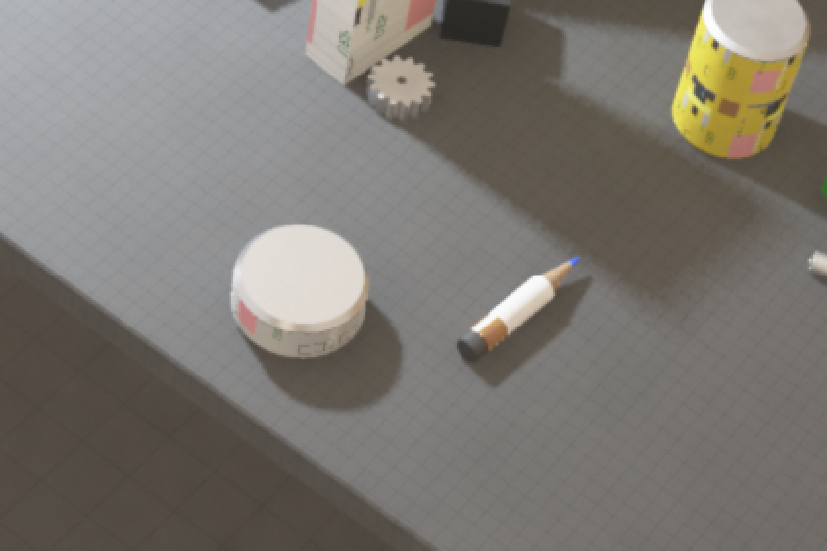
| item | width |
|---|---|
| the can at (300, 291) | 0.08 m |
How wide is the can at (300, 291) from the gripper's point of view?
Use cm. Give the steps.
Physical size ≈ 8.0 cm, as given
Answer: 8.0 cm
